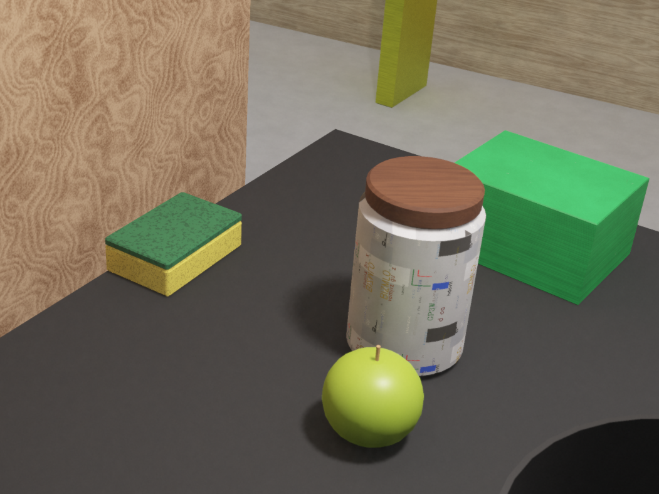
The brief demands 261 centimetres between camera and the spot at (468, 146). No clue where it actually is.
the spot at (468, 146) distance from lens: 257 centimetres
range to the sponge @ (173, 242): 76 centimetres
